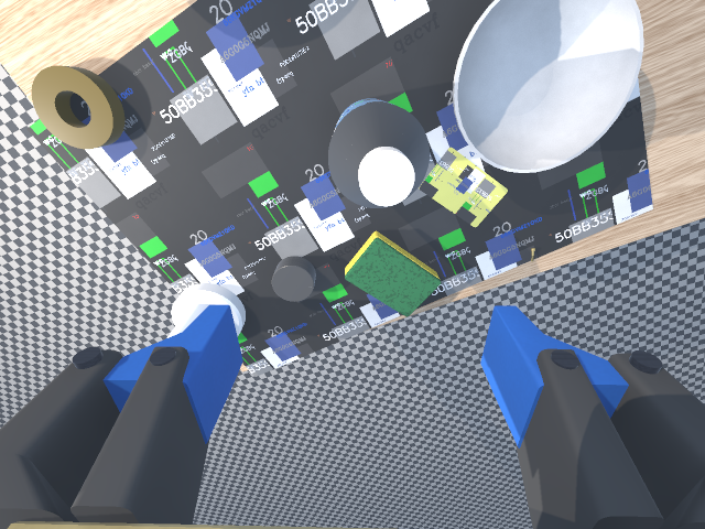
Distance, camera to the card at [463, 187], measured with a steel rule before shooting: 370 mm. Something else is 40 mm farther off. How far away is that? 410 mm.
